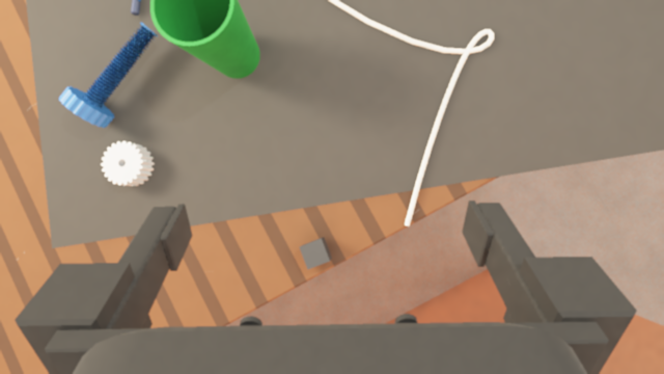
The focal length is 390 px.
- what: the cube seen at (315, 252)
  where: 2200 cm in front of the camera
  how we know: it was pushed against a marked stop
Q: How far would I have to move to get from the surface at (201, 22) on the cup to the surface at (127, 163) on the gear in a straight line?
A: Around 15.8 cm.
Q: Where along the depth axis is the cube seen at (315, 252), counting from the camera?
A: I think there's been a mix-up: it looks like 37.2 cm, not 2200 cm.
